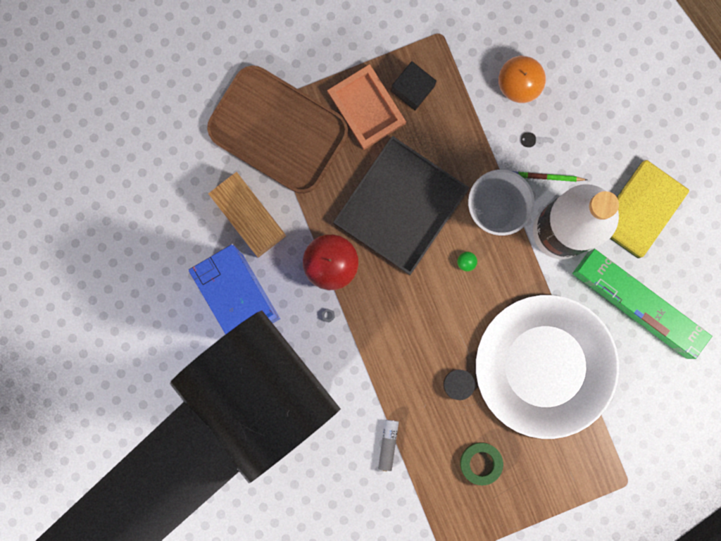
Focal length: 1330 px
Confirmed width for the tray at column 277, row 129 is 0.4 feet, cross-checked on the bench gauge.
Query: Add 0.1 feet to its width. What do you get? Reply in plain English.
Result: It works out to 0.5 feet.
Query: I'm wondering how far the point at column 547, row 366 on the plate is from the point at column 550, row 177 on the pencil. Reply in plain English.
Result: 0.8 feet
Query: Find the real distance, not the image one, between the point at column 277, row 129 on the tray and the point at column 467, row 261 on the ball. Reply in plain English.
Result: Straight line: 1 foot.
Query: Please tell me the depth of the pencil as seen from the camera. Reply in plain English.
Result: That's 5.9 feet.
